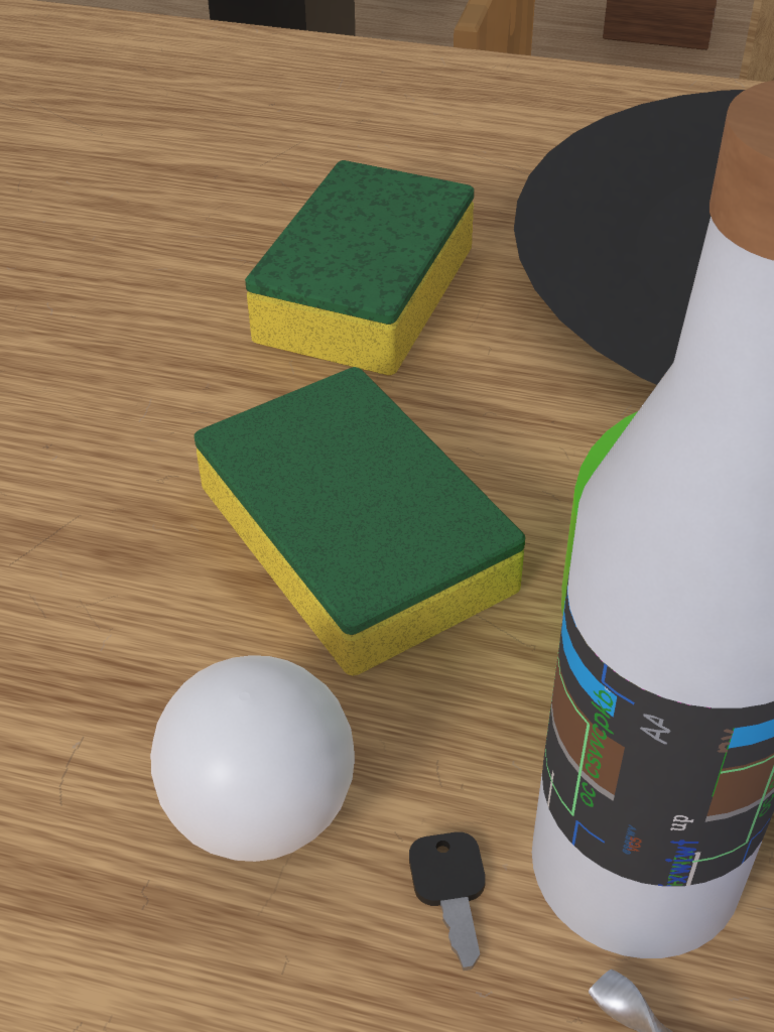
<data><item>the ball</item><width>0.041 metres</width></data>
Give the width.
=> 0.041 metres
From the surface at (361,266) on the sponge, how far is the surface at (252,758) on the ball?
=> about 0.185 metres
